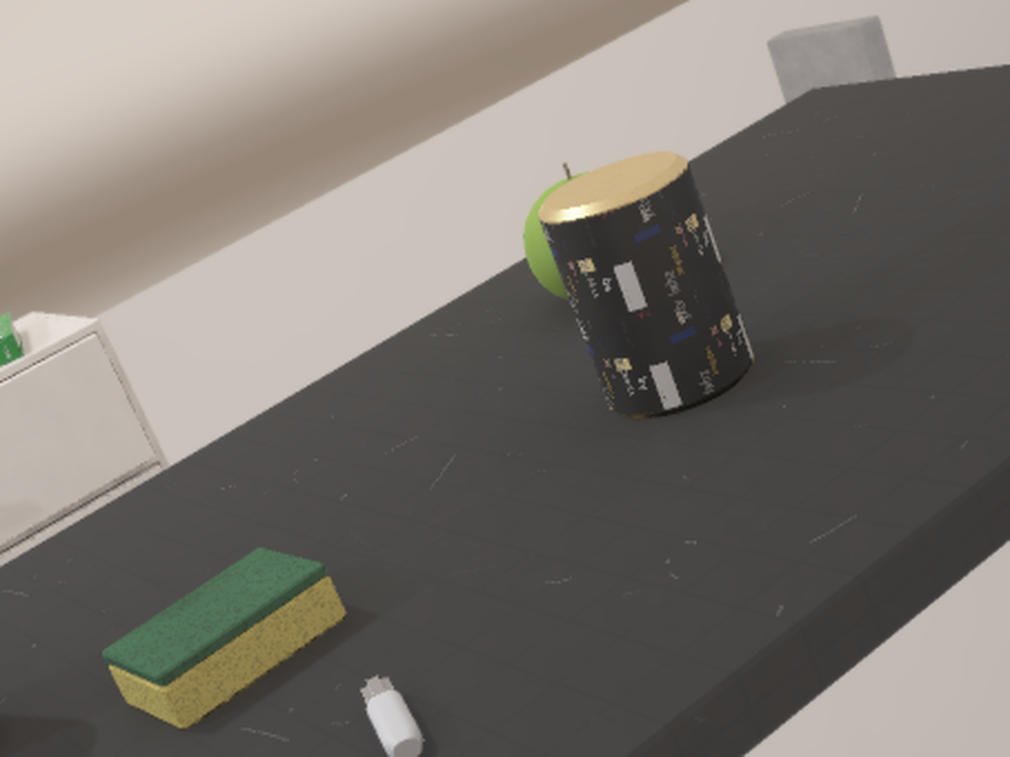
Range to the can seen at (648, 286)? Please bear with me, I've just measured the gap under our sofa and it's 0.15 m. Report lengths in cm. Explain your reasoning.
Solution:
True span ≈ 12.3 cm
Edges: (605, 165), (687, 407)
Span in pixels = √((687 - 605)² + (407 - 165)²) = 256 px
Focal length ≈ 1630 px
Depth = focal length · true span / span in pixels = 1630 · 12.3 / 256 = 78.3 cm
